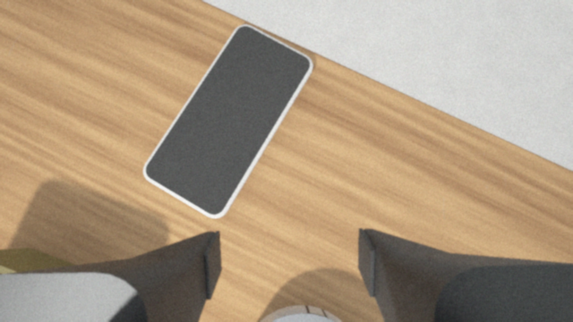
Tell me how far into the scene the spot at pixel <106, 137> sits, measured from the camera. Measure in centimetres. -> Seen from the camera, the spot at pixel <106, 137> lies at a depth of 27.6 centimetres.
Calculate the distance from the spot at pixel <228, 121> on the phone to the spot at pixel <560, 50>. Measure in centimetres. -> The distance from the spot at pixel <228, 121> on the phone to the spot at pixel <560, 50> is 115.1 centimetres.
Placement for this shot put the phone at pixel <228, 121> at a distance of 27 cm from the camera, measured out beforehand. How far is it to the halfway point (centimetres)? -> Going by the figure you gave, it's 13.5 centimetres.
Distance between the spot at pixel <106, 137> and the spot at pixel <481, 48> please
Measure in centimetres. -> The 3D distance between the spot at pixel <106, 137> and the spot at pixel <481, 48> comes to 105.9 centimetres.
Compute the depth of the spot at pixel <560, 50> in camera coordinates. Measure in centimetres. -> The distance between the lens and the spot at pixel <560, 50> is 103.1 centimetres.
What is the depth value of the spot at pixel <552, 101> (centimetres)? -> The depth of the spot at pixel <552, 101> is 100.1 centimetres.
